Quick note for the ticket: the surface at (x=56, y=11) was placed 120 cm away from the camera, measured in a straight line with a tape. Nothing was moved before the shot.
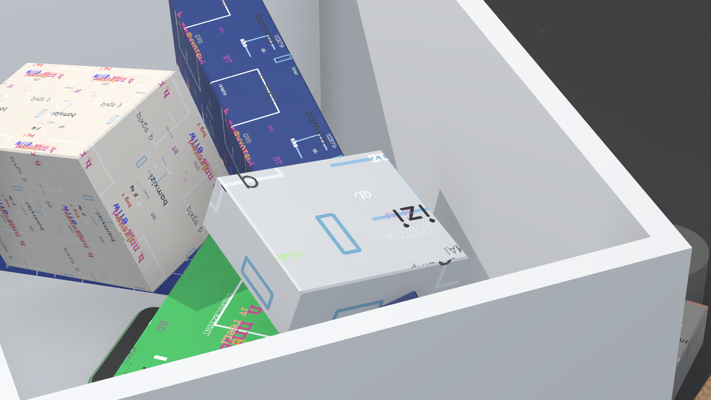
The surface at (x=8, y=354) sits 120.2 cm from the camera.
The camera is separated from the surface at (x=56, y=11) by 120 cm.
